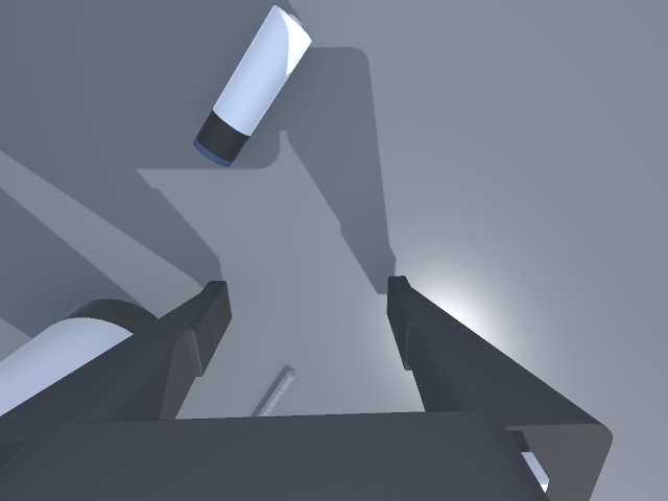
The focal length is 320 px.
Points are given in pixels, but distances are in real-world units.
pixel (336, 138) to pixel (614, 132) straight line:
4 in
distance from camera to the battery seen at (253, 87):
4 in
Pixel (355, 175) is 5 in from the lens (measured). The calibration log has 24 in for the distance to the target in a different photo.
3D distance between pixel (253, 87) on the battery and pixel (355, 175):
2 in
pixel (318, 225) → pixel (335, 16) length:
3 in
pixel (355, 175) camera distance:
5 in
